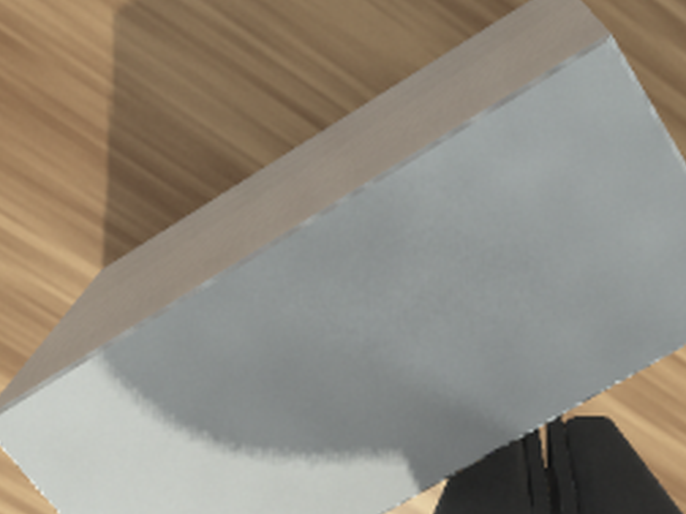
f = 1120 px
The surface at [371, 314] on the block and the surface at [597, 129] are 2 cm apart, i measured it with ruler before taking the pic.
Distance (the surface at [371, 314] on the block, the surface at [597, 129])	2 cm
